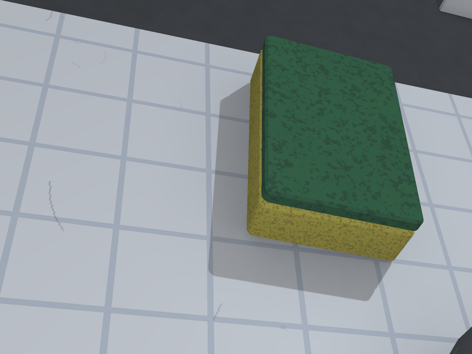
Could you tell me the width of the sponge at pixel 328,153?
Looks like 2.6 inches.
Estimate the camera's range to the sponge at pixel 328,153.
That's 9.2 inches.
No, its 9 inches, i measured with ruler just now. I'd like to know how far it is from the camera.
That's 9 inches.
